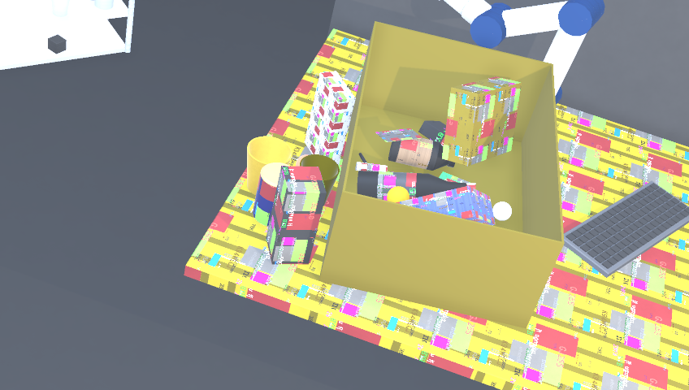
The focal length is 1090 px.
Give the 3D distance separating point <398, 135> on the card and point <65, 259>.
I get 1.27 metres.
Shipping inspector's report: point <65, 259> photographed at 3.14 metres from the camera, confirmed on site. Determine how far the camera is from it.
That's given as 3.14 metres.
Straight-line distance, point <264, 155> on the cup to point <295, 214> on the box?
It comes to 0.27 metres.
